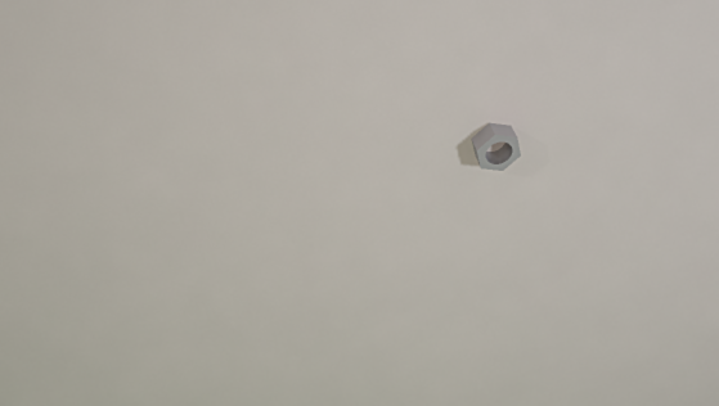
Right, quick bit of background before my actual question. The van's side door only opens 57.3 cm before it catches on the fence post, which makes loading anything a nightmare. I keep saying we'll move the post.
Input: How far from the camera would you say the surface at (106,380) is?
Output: 41.9 cm.
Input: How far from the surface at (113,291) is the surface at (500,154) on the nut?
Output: 20.8 cm.
